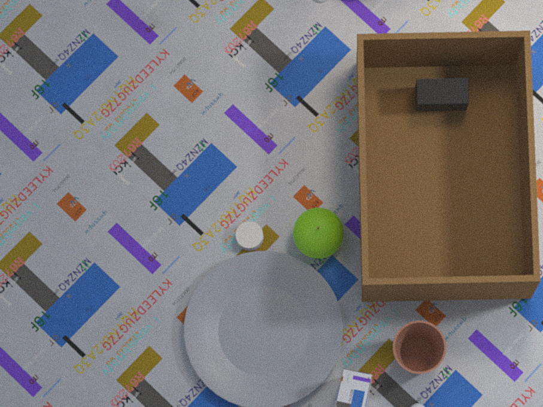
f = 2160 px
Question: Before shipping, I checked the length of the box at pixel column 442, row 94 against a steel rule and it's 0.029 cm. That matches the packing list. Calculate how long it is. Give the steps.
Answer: 0.029 cm can't be right, so I'll go by the picture.
Distance ≈ 331.9 cm
Edge pixels: (415, 95), (468, 94)
Span in pixels = √((468 − 415)² + (95 − 94)²) = 53 px
Physical span = distance × span in pixels / focal length = 331.9 × 53 / 2160 = 8.1 cm
